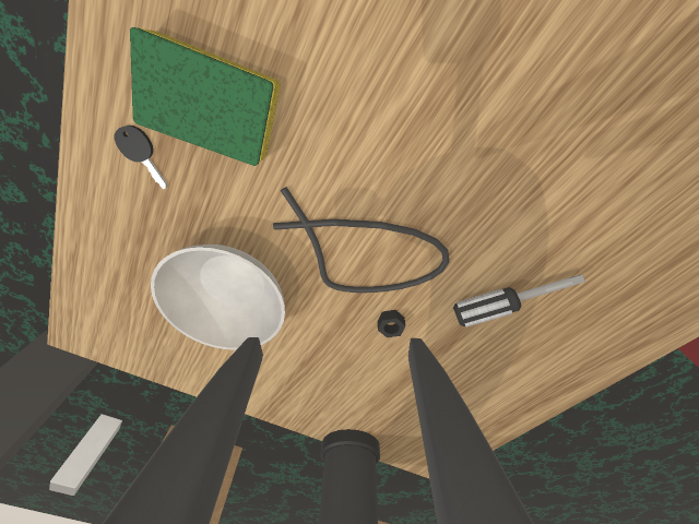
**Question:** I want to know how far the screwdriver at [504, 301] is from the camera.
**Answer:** It's 28 centimeters away.

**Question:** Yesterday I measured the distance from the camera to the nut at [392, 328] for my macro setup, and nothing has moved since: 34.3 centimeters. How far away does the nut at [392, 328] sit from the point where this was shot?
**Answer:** 34.3 centimeters.

